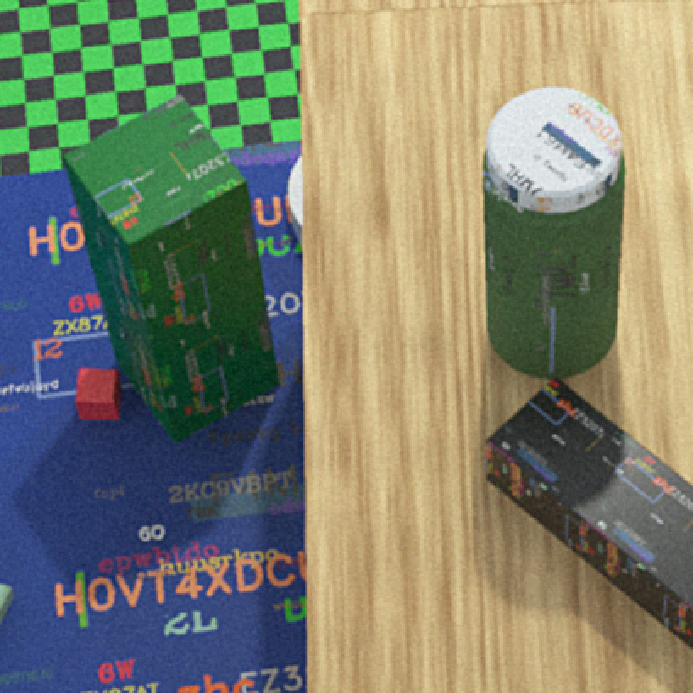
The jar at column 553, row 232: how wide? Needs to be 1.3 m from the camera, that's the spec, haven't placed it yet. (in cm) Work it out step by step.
Depth ≈ 115.0 cm
Edges: (483, 233), (620, 233)
Size in pixels = 620 − 483 = 137 px
Focal length ≈ 2700 px
Actual size = depth × size in pixels / focal length = 115.0 × 137 / 2700 = 5.8 cm
